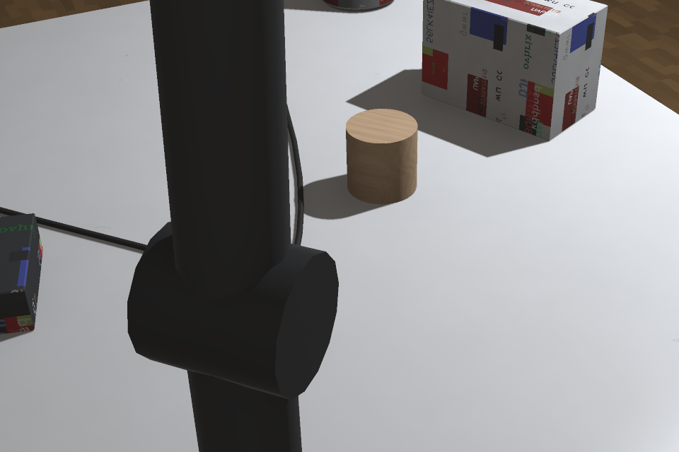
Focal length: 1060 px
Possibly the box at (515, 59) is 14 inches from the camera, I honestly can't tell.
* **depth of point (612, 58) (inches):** 93.5
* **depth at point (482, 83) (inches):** 30.8
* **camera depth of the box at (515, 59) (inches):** 29.5
